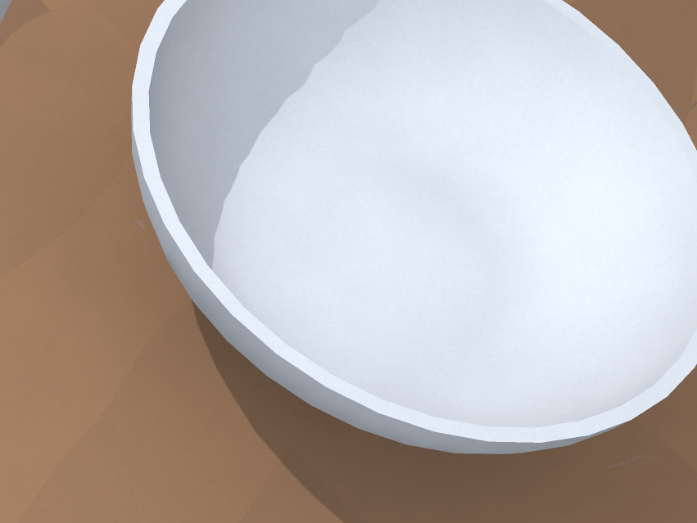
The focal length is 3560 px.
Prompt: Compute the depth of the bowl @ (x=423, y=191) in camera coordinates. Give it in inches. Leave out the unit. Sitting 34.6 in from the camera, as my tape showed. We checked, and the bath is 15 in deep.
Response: 34.6

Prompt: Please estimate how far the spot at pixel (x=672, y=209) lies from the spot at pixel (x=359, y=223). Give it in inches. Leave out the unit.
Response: 3

